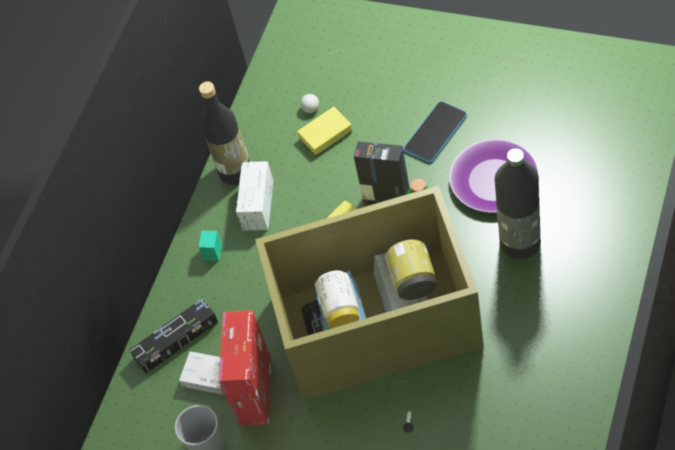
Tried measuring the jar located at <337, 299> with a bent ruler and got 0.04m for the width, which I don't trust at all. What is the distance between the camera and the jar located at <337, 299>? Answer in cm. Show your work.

Actual size ≈ 6.6 cm
Edge pixels: (321, 303), (353, 293)
Size in the image = √((353 - 321)² + (303 - 293)²) = 34 px
Focal length ≈ 1410 px
Depth = focal length × actual size / size in the image = 1410 × 6.6 / 34 = 273.7 cm
